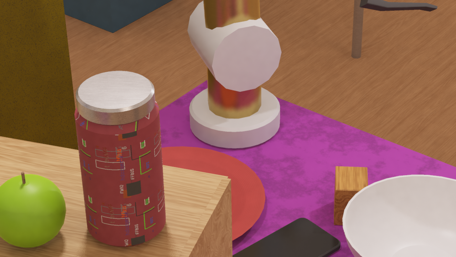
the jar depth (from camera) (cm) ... 82.2
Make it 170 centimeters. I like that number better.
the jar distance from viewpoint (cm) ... 82.2
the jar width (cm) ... 6.4
